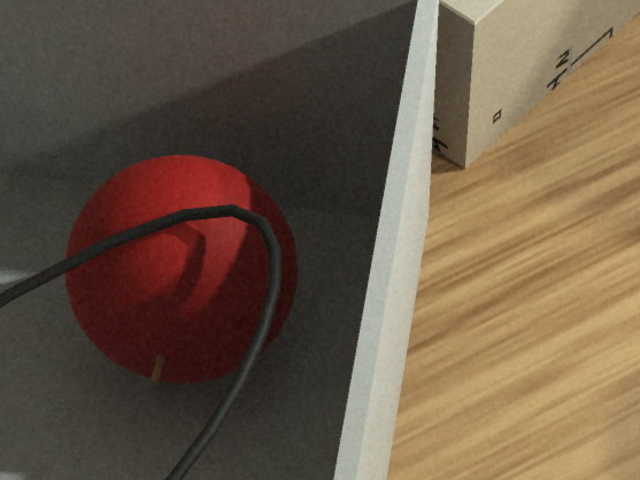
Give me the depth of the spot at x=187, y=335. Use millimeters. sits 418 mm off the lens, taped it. You said it's 418 mm.
